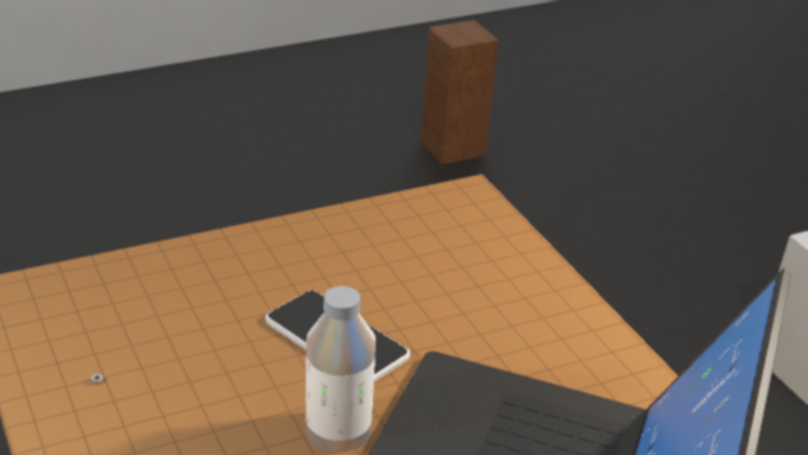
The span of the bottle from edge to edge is 57 millimeters.
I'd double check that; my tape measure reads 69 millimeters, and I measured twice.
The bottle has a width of 69 millimeters.
